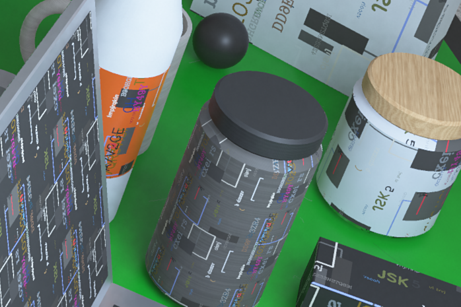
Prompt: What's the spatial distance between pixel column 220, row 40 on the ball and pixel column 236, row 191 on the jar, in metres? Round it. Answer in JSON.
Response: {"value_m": 0.27}

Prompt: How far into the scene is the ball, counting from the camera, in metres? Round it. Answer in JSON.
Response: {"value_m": 1.32}

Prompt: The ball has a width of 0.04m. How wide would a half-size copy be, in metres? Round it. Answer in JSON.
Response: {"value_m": 0.02}

